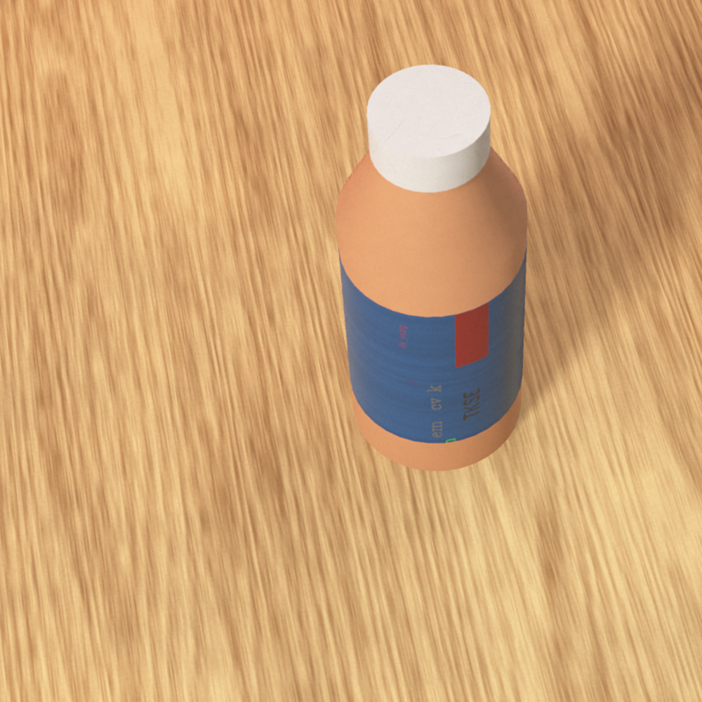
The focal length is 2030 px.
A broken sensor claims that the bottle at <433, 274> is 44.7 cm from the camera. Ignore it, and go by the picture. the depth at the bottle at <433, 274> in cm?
50.9 cm.

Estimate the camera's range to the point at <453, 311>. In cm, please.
51.9 cm.

